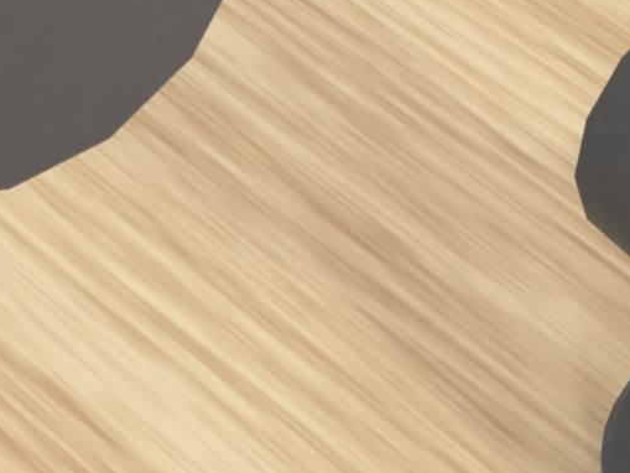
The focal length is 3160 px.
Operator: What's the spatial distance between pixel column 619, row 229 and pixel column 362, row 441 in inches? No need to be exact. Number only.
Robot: 7
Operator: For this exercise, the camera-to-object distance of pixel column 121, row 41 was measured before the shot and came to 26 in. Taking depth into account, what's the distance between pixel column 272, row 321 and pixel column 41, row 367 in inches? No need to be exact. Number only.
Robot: 4
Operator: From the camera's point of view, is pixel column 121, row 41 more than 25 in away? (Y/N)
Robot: Y
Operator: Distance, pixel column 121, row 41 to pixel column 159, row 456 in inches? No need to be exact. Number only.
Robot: 24
